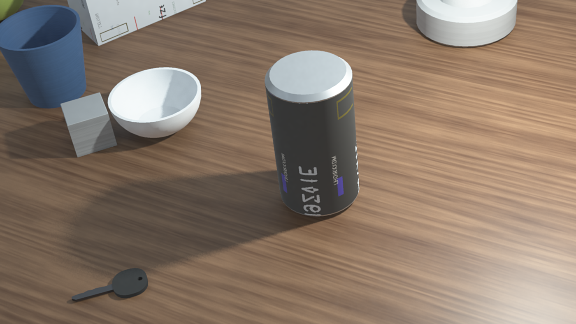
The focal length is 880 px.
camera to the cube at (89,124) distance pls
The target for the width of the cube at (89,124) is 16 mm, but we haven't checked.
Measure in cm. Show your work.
Real size ≈ 3.7 cm
Endpoints: (68, 130), (109, 118)
Apparent size = √((109 − 68)² + (130 − 118)²) = 43 px
Depth = focal length × real size / apparent size = 880 × 3.7 / 43 = 75.7 cm
